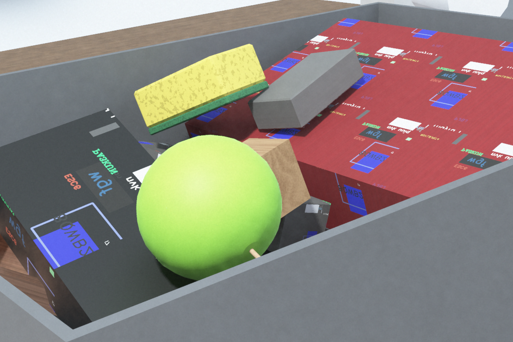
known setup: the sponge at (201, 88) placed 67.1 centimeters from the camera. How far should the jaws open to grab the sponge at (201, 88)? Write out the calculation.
Depth: about 67.1 cm, as given
Edge pixels: (191, 65), (210, 111)
Span in pixels = sqrt((210 - 191)^2 + (111 - 65)^2) = 50 px
Focal length: about 880 px
Physical span = depth * span in pixels / focal length = 67.1 * 50 / 880 = 3.8 cm
